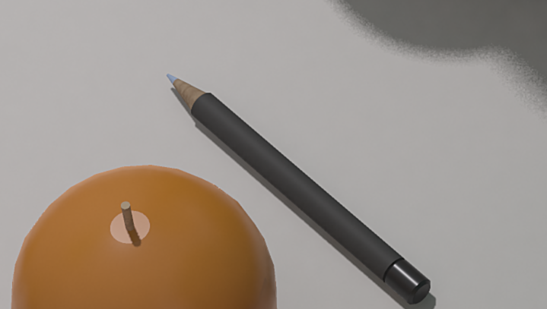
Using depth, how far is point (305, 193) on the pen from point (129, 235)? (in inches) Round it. About 4 inches.
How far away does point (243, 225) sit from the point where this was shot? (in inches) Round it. Roughly 23 inches.
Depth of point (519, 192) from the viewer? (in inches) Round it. It's 26 inches away.
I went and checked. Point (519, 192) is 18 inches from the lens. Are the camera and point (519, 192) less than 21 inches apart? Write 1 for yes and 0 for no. 1
